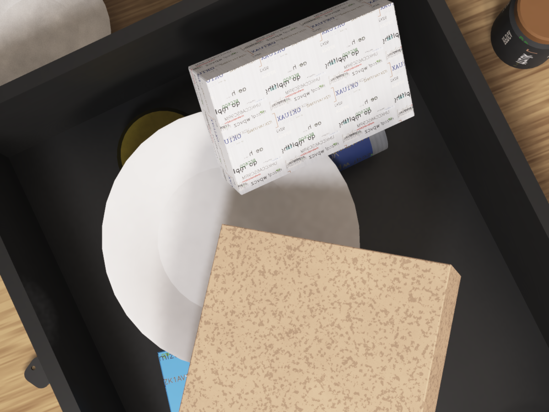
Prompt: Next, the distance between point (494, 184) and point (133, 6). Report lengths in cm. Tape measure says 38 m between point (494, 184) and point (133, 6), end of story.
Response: Roughly 38 centimeters. The 38 m figure must have the wrong number or unit.

